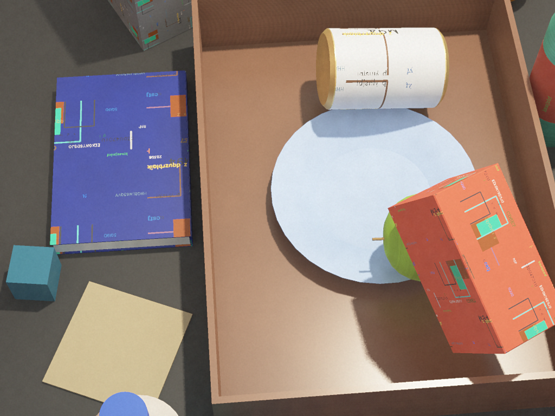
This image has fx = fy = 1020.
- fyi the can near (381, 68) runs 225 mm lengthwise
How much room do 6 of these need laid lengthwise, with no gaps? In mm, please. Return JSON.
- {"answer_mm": 1350}
